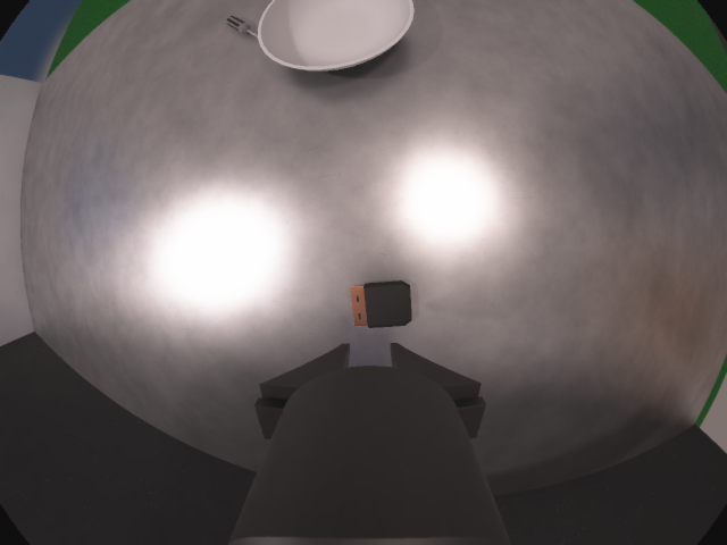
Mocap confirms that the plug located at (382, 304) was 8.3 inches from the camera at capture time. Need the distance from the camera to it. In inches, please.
8.3
